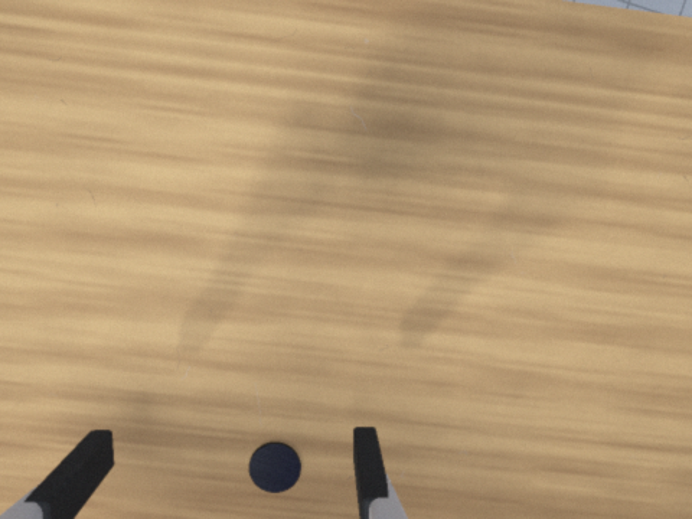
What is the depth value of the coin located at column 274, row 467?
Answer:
19.9 centimetres
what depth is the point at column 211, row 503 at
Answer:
20.2 centimetres
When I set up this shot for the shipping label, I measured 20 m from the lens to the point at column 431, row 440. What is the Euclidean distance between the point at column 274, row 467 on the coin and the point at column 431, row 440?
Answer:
5.8 centimetres
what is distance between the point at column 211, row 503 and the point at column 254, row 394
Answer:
4.5 centimetres
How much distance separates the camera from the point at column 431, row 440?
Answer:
Roughly 20.3 centimetres. The 20 m figure must have the wrong number or unit.
